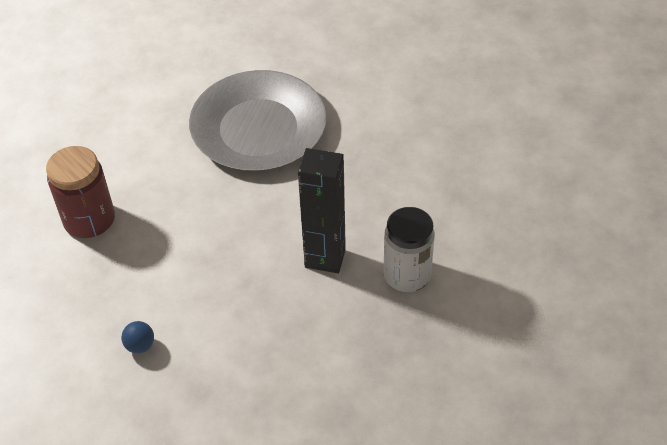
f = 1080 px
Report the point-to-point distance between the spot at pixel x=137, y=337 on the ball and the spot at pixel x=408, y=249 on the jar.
34cm.
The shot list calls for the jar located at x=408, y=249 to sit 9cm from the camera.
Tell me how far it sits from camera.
129cm.
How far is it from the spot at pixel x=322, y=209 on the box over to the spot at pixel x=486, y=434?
32cm.
